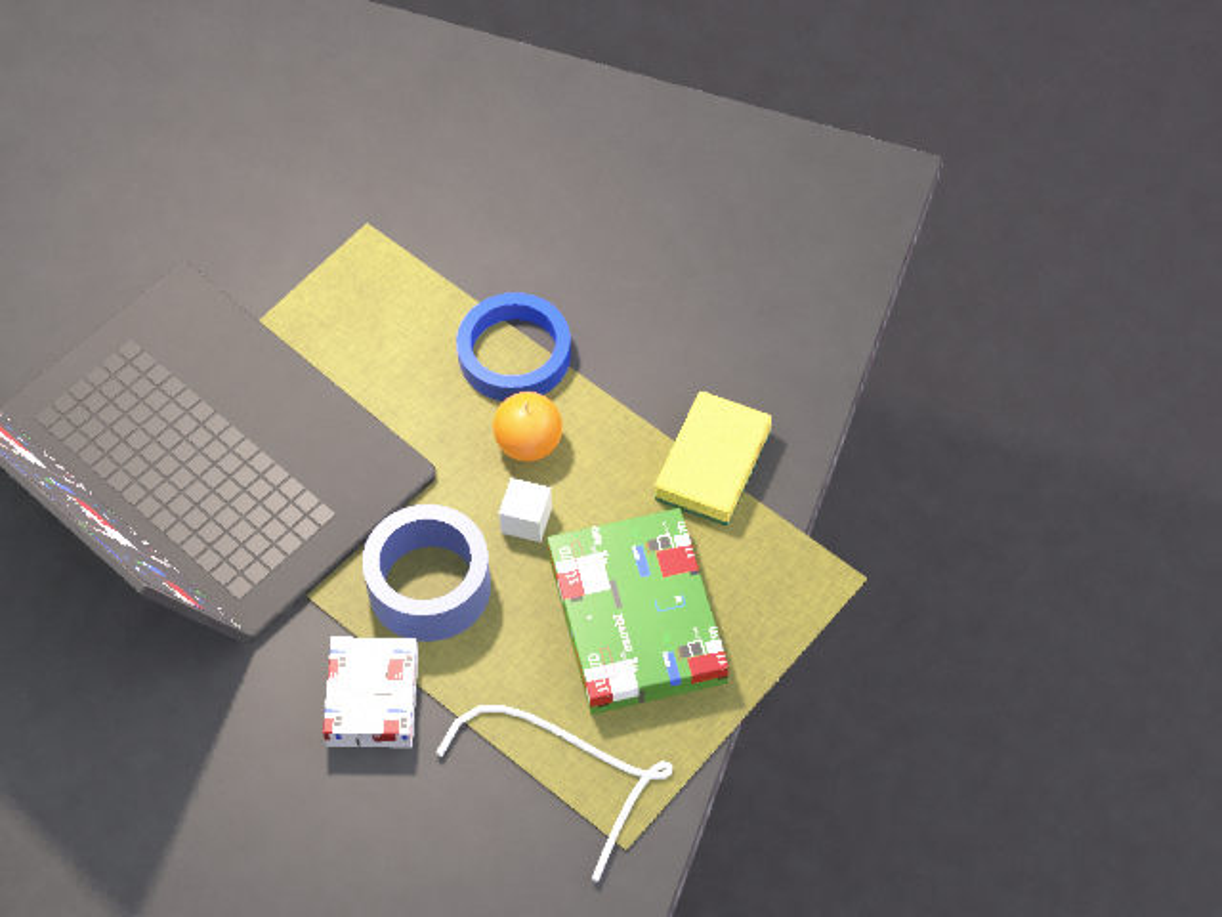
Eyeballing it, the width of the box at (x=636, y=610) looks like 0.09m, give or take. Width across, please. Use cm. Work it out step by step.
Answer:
Depth ≈ 190.6 cm
Endpoints: (567, 628), (704, 592)
Span in the image = √((704 − 567)² + (628 − 592)²) = 142 px
Focal length ≈ 2330 px
Real span = depth × span in the image / focal length = 190.6 × 142 / 2330 = 11.6 cm
